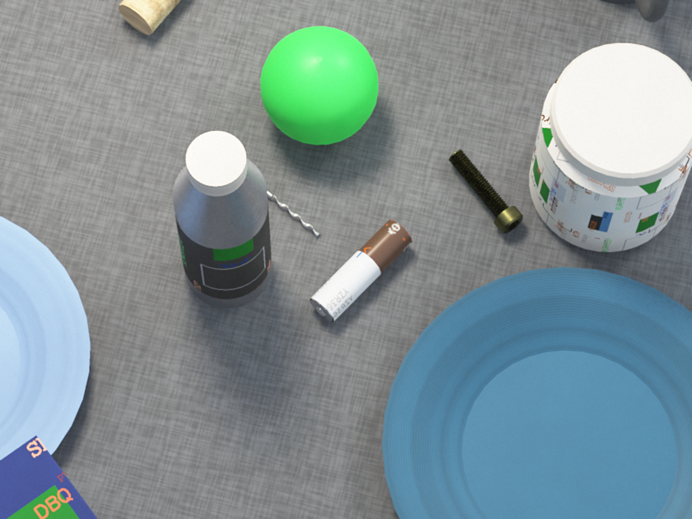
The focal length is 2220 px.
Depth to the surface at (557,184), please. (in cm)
119.5 centimeters
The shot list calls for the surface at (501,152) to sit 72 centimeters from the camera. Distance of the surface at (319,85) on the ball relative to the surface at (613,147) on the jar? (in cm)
16.9 centimeters
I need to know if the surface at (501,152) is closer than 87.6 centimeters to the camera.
Nope
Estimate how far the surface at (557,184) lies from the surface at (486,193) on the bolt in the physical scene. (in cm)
6.5 centimeters
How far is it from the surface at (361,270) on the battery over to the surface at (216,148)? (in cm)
15.3 centimeters
